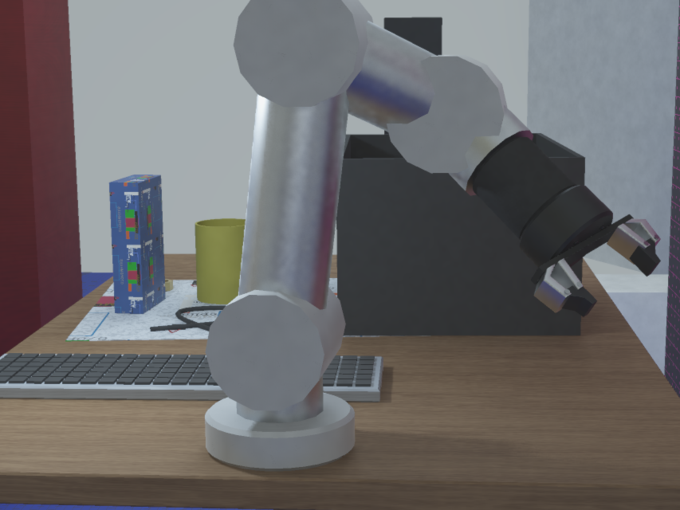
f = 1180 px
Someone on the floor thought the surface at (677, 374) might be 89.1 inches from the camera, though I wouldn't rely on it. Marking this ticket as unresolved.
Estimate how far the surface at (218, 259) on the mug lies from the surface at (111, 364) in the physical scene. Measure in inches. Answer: 15 inches
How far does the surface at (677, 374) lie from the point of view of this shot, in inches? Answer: 76.1 inches
